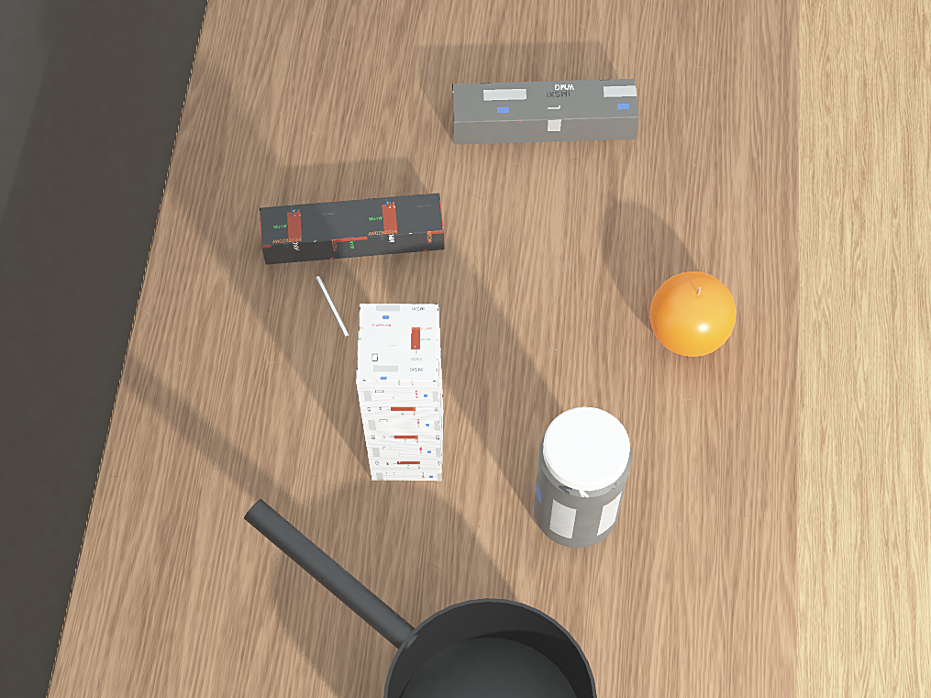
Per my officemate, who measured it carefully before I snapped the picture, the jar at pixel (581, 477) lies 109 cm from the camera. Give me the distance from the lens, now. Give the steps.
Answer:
Distance ~ 109.0 cm, as given
There's nothing to calculate: the depth is 109.0 cm.
